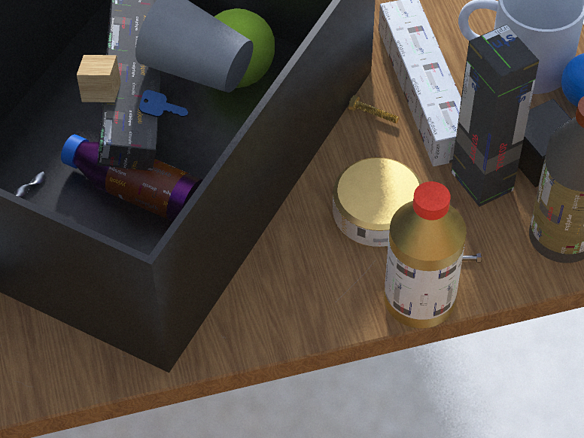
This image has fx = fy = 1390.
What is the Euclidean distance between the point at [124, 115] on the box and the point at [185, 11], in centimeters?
11 cm
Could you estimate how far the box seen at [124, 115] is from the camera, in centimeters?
127.2 cm
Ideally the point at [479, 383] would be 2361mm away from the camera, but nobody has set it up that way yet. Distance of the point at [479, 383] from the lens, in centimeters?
218 cm
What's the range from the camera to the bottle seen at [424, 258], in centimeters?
115.9 cm
